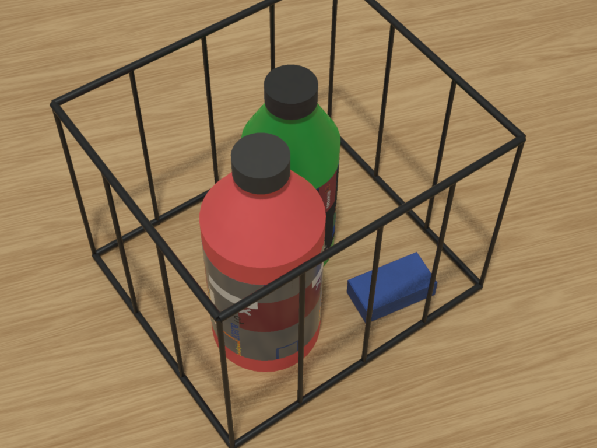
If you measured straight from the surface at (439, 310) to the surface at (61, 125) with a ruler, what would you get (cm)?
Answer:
Taking depth into account, the surface at (439, 310) and the surface at (61, 125) are 26 cm apart.
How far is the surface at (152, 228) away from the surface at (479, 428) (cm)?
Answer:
The Euclidean distance from the surface at (152, 228) to the surface at (479, 428) measures 23.8 cm.
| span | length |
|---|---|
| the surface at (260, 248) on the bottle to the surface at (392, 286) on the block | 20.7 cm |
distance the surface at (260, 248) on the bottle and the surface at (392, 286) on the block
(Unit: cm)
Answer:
Going straight from the surface at (260, 248) on the bottle to the surface at (392, 286) on the block covers 20.7 cm.
